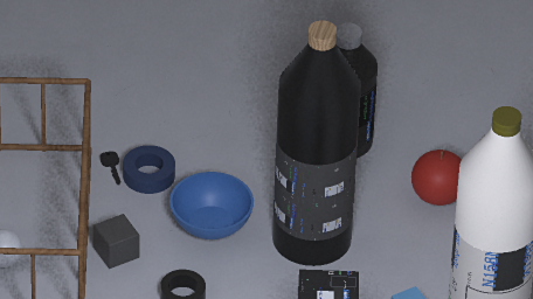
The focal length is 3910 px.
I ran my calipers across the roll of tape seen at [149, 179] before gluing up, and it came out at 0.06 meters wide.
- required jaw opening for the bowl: 0.09 meters
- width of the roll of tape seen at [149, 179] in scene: 0.06 meters
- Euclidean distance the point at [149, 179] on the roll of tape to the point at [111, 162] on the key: 0.06 meters
